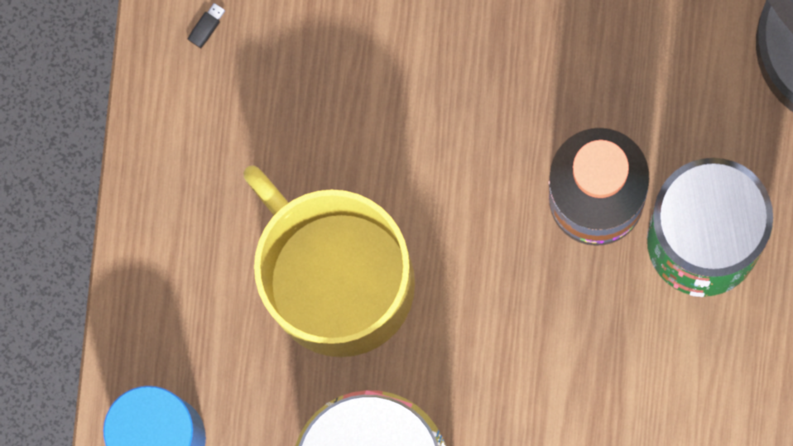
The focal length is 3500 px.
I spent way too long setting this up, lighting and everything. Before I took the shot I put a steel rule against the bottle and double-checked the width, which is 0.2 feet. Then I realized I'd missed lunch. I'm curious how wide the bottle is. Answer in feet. It's 0.2 feet, as stated.
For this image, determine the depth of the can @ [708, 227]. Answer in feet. 7 feet from the camera.
